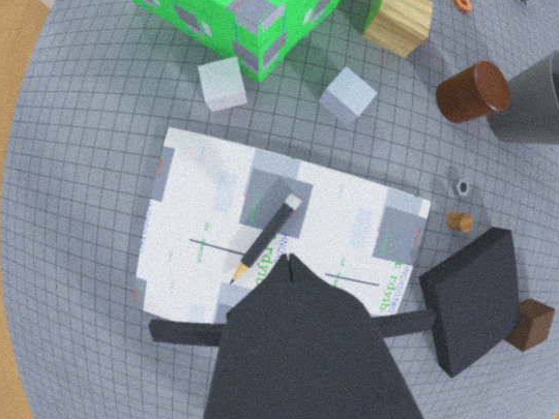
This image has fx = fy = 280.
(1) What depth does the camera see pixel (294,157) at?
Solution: The depth is 226 millimetres.
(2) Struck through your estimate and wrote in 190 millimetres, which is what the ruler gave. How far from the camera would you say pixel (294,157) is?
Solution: The answer is 190 millimetres.
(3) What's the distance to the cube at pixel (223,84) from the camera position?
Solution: 158 millimetres.
